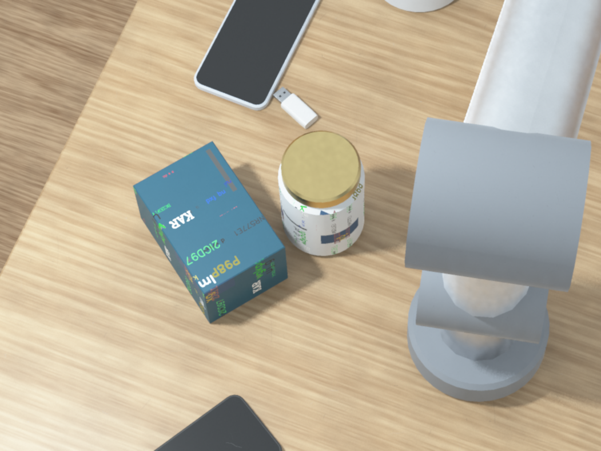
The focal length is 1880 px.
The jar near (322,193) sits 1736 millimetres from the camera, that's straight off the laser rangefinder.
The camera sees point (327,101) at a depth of 1917 millimetres.
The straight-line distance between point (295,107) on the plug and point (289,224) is 150 millimetres.
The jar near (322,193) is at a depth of 1736 millimetres.
